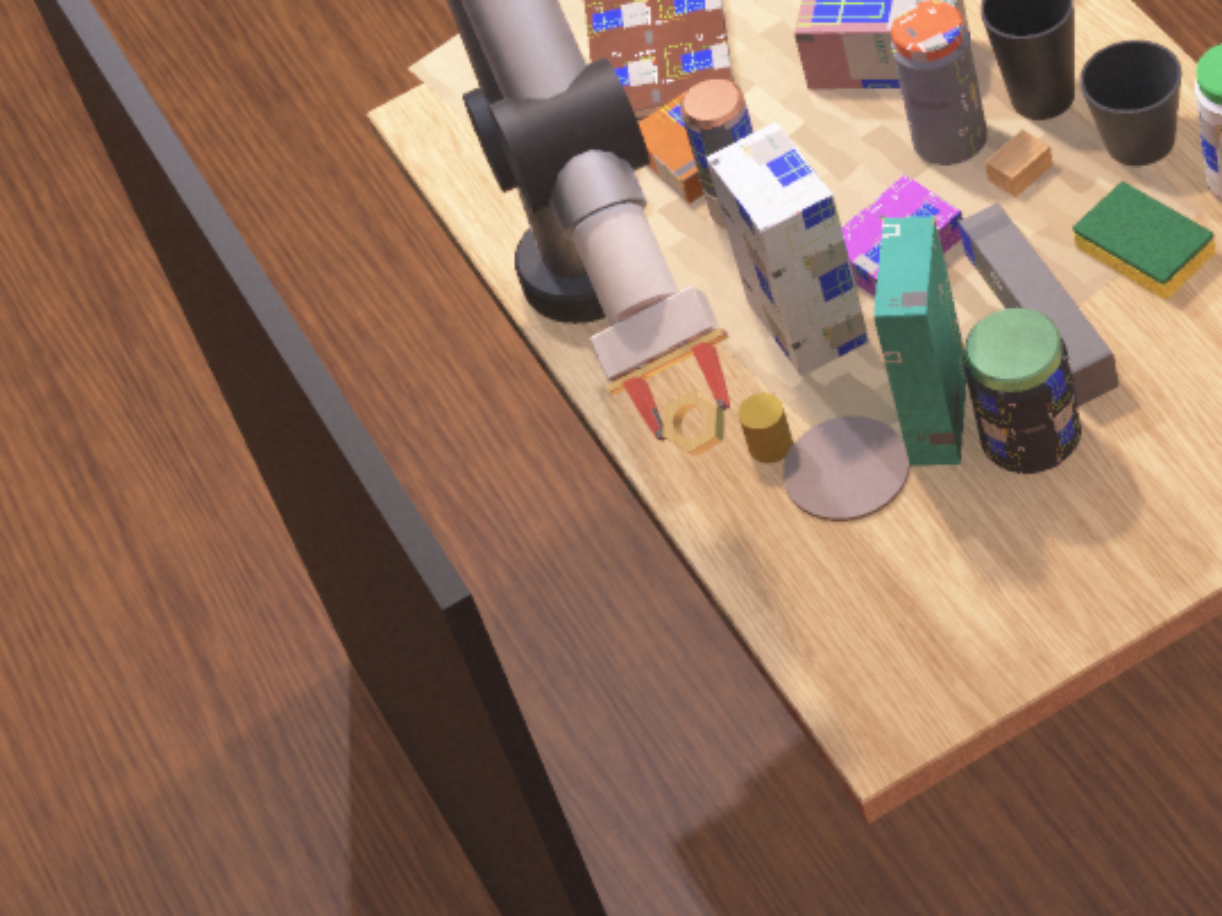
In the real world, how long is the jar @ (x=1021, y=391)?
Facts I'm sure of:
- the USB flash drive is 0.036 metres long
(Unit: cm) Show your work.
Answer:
Depth ~ 248.3 cm
Endpoints: (1005, 309), (1038, 471)
Apparent size = sqrt((1038 - 1005)**2 + (471 - 309)**2) = 165 px
Focal length ~ 3310 px
Physical size = depth * apparent size / focal length = 248.3 * 165 / 3310 = 12.4 cm
